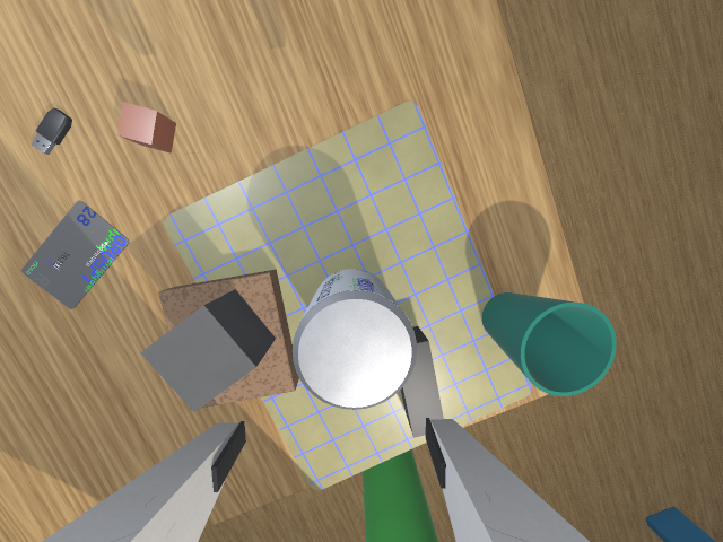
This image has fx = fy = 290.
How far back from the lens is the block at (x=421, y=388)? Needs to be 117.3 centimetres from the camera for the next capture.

25 centimetres.

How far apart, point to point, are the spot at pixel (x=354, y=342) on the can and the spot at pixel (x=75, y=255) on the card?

27.4 centimetres.

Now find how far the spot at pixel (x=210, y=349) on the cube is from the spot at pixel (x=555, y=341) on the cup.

27.4 centimetres.

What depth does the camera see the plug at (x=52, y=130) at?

24 centimetres.

